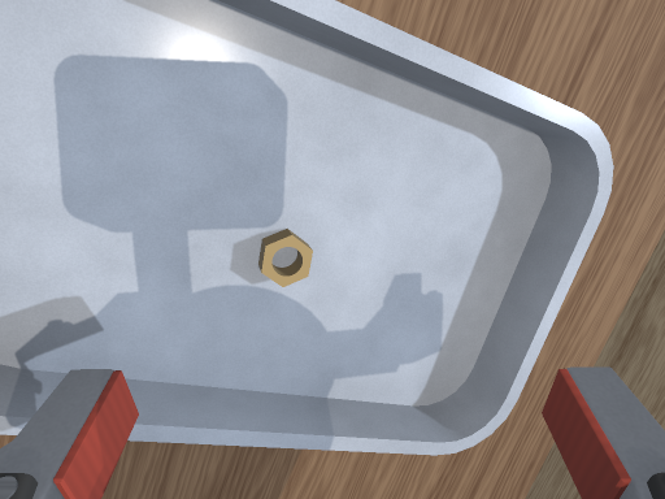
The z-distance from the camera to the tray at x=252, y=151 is 0.16 m.
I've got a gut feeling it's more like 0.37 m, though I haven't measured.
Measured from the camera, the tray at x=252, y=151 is 0.16 m away.
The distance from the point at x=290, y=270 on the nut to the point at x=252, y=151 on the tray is 0.05 m.
